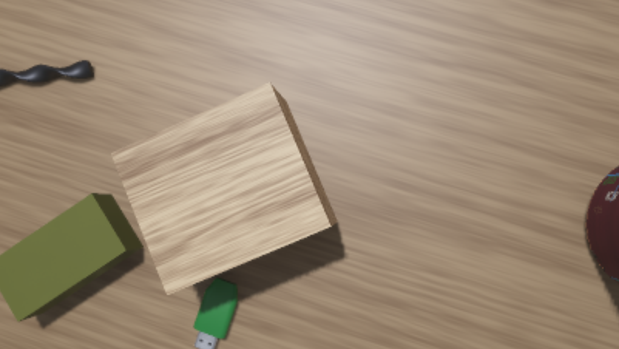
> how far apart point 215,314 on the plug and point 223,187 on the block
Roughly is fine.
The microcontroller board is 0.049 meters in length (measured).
0.06 meters or so.
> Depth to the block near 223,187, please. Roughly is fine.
Estimated at 0.22 meters.
